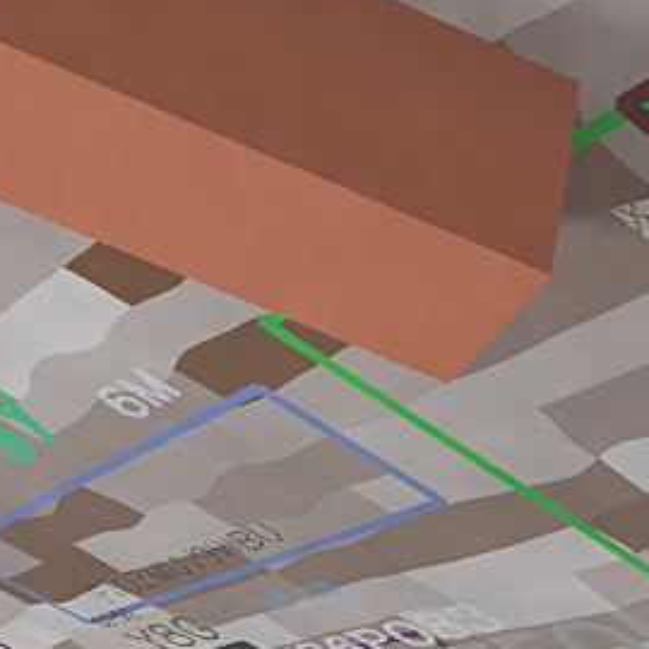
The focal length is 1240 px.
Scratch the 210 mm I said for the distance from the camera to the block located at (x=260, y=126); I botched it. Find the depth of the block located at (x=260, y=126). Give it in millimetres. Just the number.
163
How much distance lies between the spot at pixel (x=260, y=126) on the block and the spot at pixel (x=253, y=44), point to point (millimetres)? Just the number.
14
